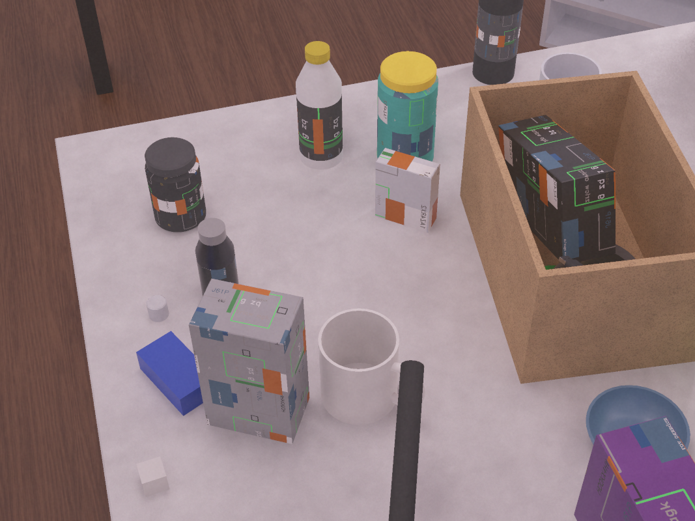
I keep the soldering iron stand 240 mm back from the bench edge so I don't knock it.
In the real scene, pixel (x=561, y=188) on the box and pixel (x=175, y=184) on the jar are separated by 448 mm, point to point.
